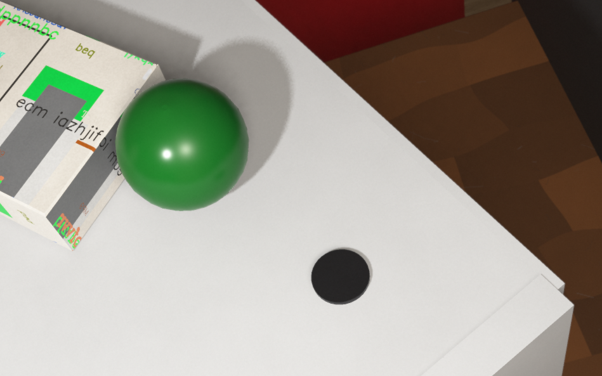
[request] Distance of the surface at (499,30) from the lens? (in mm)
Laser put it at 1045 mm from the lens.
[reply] 1045 mm.
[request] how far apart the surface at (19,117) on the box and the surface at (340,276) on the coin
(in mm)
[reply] 174 mm.
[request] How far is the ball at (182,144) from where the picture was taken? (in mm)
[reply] 451 mm.
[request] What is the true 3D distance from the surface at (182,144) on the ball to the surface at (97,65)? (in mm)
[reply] 84 mm.
